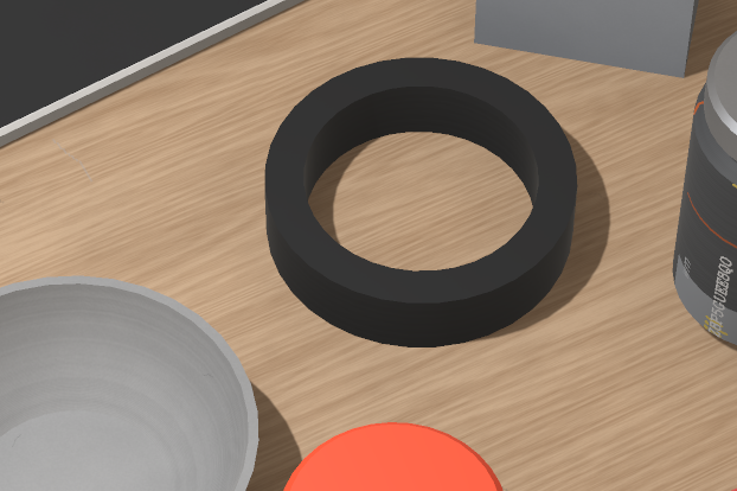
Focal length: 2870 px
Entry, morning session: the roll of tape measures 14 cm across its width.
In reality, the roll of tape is 14 cm wide.
